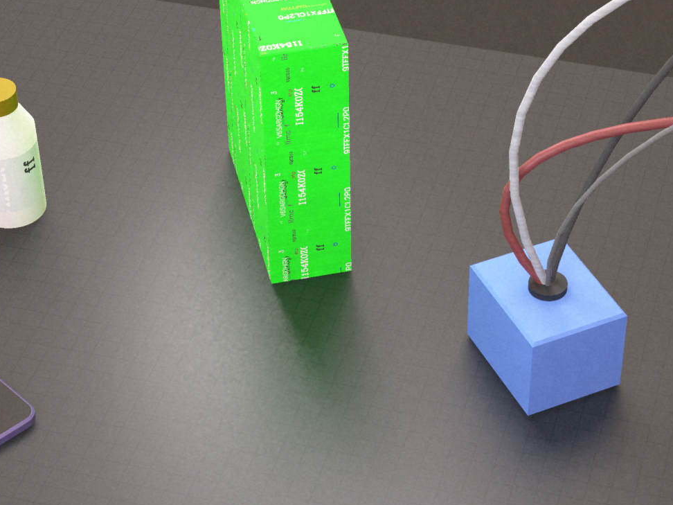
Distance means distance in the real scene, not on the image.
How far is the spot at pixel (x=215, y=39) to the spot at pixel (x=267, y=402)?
0.43 metres
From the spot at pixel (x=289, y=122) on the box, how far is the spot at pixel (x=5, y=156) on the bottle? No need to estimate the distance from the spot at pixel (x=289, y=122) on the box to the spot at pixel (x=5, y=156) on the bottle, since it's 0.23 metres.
0.23 metres
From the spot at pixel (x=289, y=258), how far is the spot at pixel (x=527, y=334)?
0.21 metres
